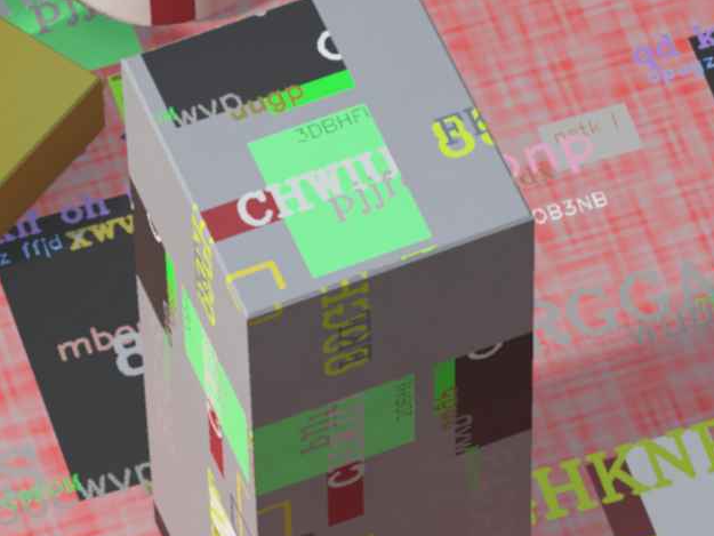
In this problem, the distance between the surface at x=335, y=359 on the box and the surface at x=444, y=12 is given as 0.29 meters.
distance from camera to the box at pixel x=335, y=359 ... 1.6 meters
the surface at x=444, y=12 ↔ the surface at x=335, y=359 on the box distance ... 0.29 meters
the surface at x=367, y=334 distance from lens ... 1.6 meters
